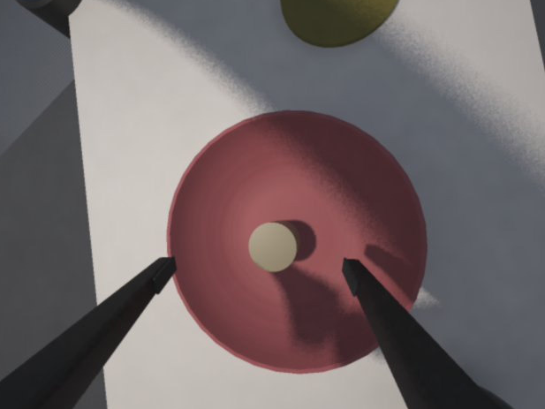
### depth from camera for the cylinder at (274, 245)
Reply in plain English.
The depth is 14.8 centimeters.

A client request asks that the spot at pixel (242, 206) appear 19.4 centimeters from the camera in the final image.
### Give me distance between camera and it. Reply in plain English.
That's 19.1 centimeters.

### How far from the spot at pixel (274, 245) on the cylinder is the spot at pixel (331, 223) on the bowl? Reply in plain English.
My estimate is 5.7 centimeters.

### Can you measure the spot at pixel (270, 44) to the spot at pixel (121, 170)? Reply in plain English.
Looks like 19.7 centimeters.

